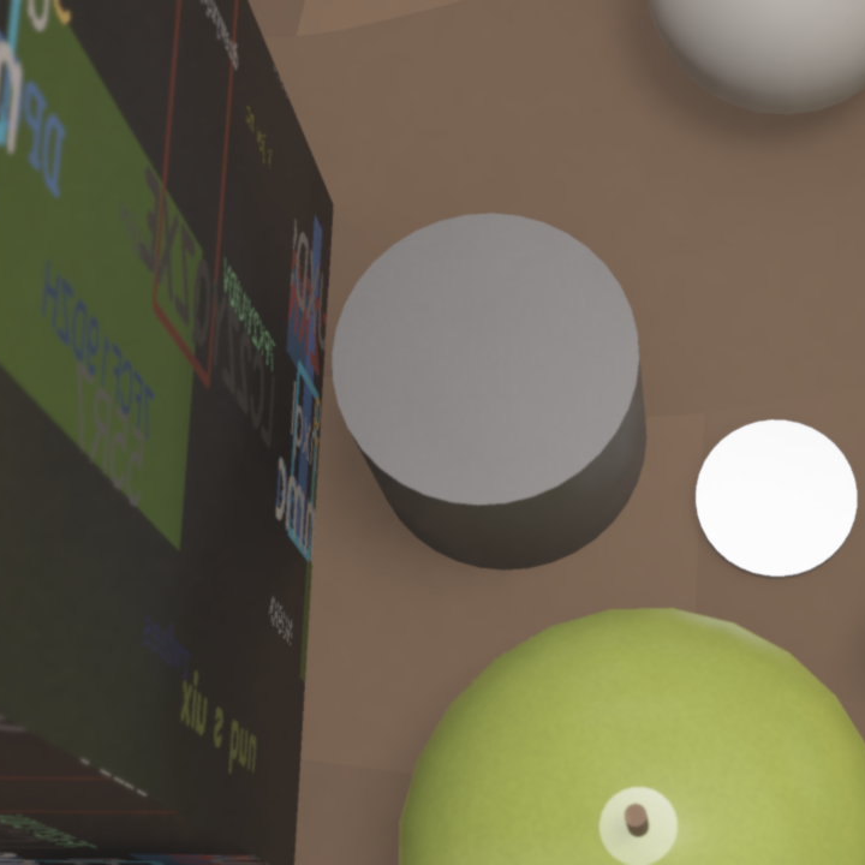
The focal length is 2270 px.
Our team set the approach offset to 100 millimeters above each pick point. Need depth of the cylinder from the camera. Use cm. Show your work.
True size ~ 3.9 cm
Edges: (339, 407), (640, 378)
Size in pixels = sqrt((640 - 339)**2 + (407 - 378)**2) = 302 px
Distance = focal length * true size / size in pixels = 2270 * 3.9 / 302 = 29.3 cm
